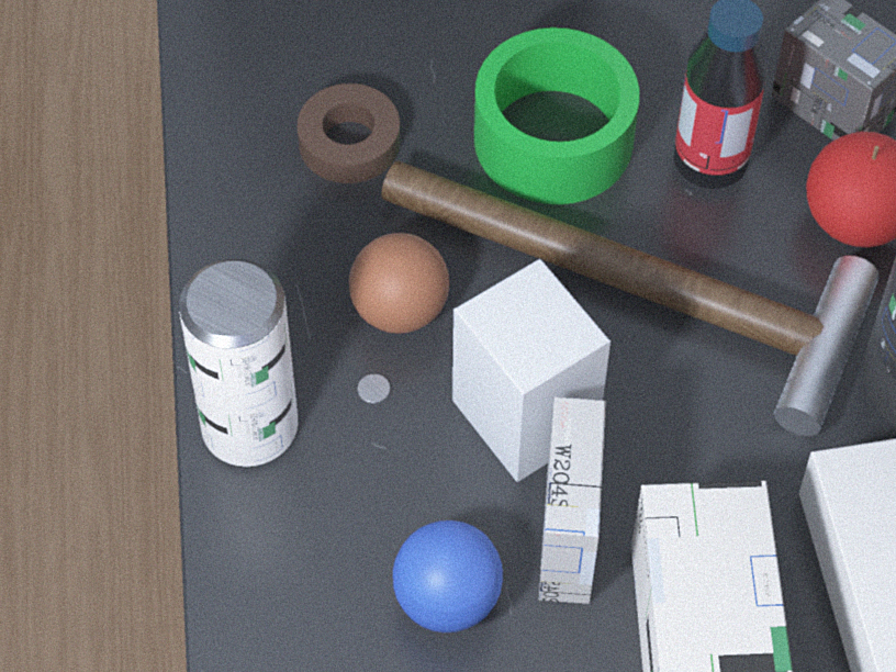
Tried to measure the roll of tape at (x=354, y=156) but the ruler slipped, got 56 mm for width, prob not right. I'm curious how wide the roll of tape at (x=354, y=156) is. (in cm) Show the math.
Distance ≈ 125.6 cm
Opposite edges: (298, 133), (399, 133)
Size in the image = 399 − 298 = 101 px
Focal length ≈ 2080 px
Actual size = distance × size in the image / focal length = 125.6 × 101 / 2080 = 6.1 cm
